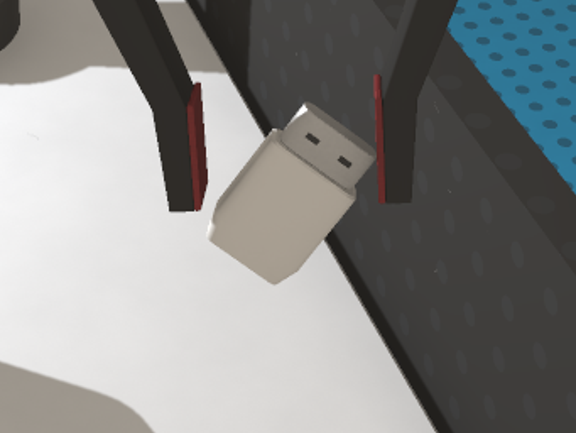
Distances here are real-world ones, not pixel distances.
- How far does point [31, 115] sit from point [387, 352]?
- Going straight from point [387, 352] to point [31, 115] covers 22.9 cm.
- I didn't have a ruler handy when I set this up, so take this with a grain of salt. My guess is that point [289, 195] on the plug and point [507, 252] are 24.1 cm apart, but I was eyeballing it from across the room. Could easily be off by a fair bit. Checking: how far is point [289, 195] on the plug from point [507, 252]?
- Between point [289, 195] on the plug and point [507, 252], the distance is 23.2 cm.
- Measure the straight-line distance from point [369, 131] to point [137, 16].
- In the real scene, point [369, 131] and point [137, 16] are separated by 35 cm, point to point.
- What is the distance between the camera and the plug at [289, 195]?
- The distance from the camera to the plug at [289, 195] is 37.3 cm.
